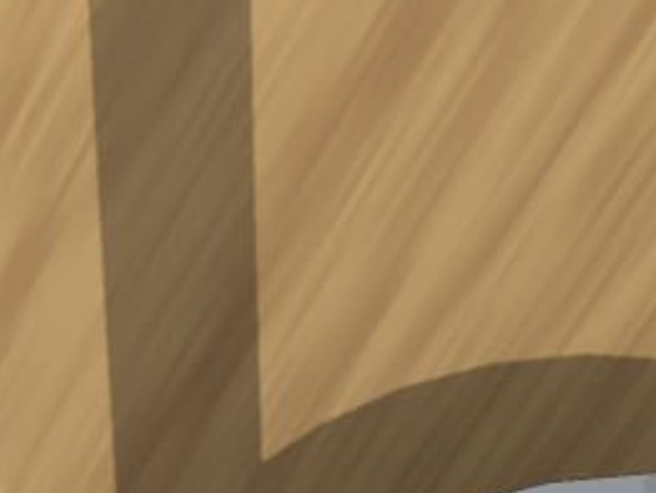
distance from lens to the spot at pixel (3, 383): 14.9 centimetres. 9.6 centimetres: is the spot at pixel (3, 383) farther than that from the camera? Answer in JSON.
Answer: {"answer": true}
